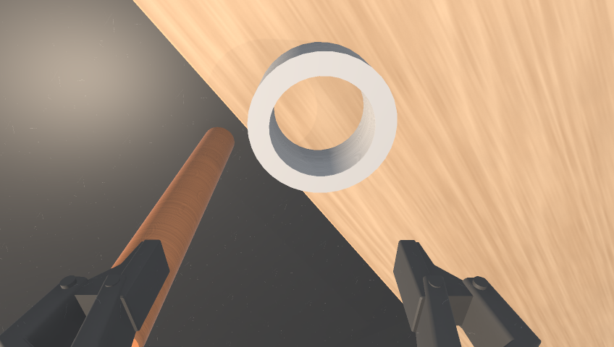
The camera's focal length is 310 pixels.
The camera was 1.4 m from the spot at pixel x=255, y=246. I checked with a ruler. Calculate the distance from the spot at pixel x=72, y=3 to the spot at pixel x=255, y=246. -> 1.07 m
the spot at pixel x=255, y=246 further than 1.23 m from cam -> Yes
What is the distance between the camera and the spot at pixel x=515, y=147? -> 0.34 m
